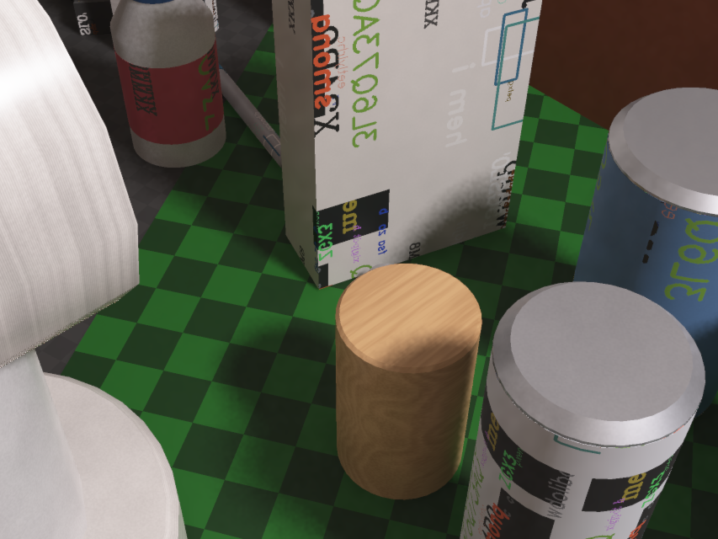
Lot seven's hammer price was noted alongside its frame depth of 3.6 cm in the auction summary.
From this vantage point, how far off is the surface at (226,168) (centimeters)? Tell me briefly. 50 cm from the camera.
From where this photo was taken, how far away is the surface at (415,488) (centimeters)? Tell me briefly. I'd say 36 cm.
